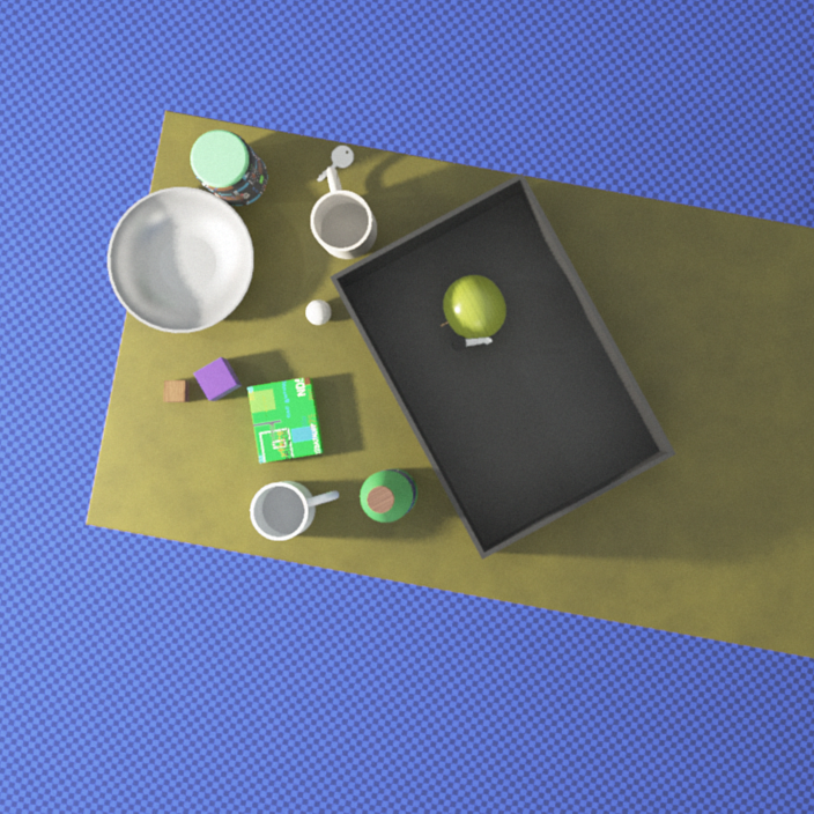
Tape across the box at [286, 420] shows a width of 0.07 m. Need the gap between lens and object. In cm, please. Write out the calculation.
Physical span ≈ 7.0 cm, as given
Edge pixels: (255, 424), (317, 414)
Span in pixels = √((317 - 255)² + (424 - 414)²) = 63 px
Focal length ≈ 1650 px
Depth = focal length · physical span / span in pixels = 1650 · 7.0 / 63 = 183.3 cm
